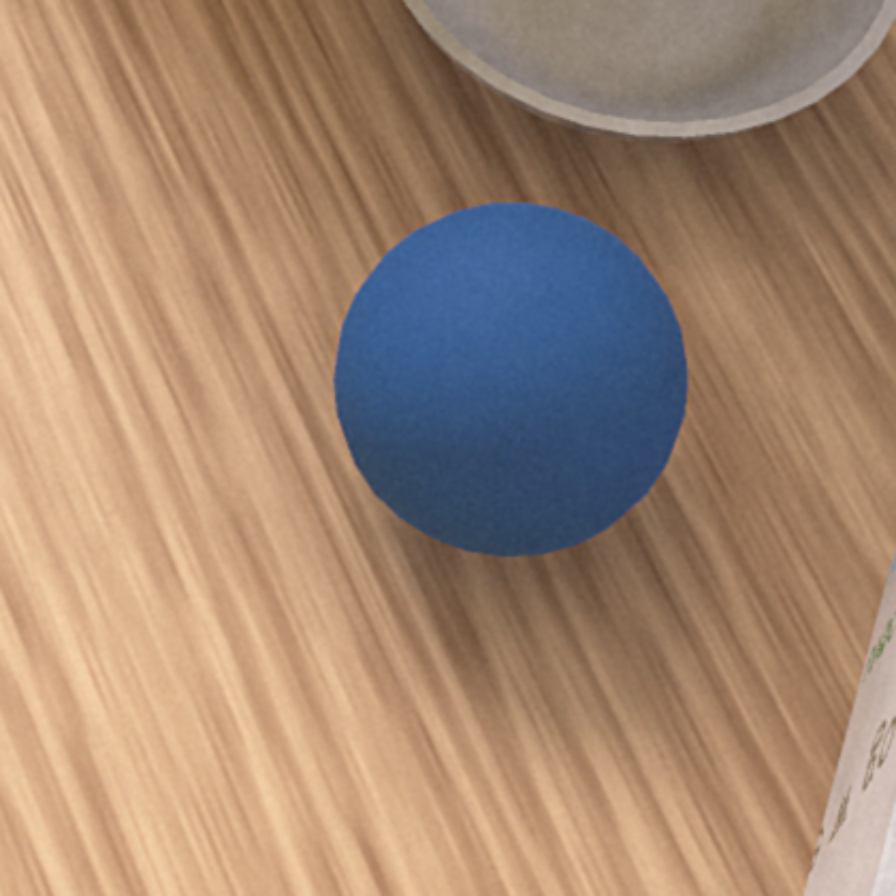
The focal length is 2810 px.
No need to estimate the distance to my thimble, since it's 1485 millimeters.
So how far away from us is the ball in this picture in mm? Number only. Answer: 423
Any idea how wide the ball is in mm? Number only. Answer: 55
